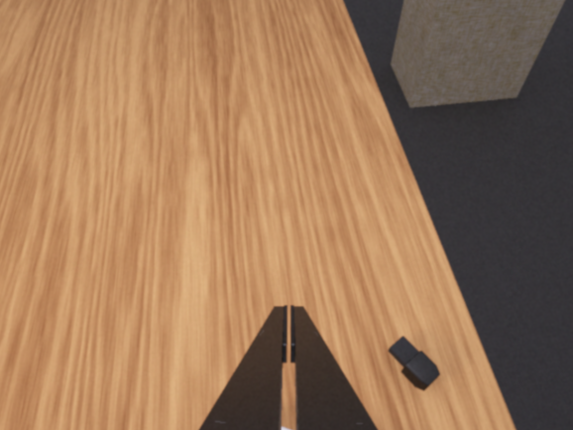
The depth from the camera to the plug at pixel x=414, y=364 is 32.8 cm.
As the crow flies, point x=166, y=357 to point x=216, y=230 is 12.3 cm.
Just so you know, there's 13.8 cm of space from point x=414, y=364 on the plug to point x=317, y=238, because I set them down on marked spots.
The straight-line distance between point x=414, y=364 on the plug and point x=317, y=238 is 13.8 cm.
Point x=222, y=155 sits 47.8 cm from the camera.
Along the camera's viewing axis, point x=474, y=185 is 157.8 cm out.
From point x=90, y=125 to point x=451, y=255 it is 118.7 cm.
